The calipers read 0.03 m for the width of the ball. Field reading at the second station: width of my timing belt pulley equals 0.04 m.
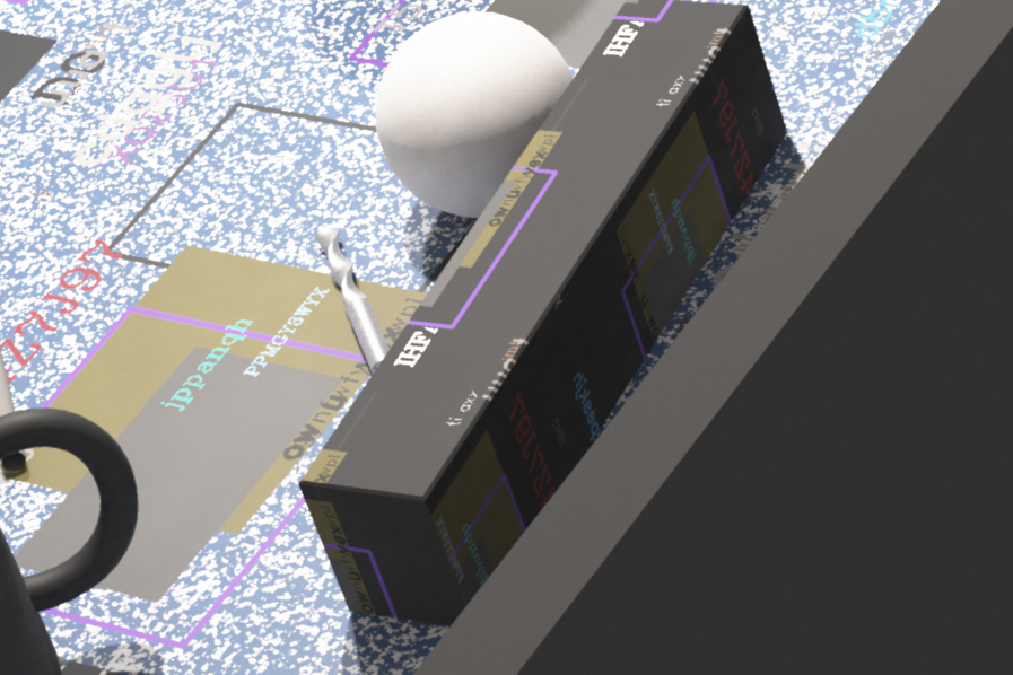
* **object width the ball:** 0.03 m
